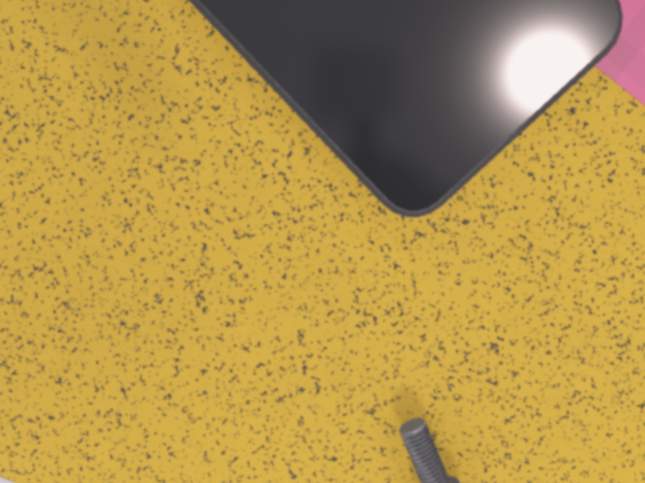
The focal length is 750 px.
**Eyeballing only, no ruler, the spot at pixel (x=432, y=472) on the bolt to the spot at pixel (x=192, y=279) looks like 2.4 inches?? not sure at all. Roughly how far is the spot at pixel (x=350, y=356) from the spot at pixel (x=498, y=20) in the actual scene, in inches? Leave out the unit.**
3.8

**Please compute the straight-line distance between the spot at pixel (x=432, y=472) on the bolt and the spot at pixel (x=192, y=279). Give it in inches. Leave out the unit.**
3.3

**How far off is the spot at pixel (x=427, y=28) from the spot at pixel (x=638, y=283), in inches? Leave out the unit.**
3.5

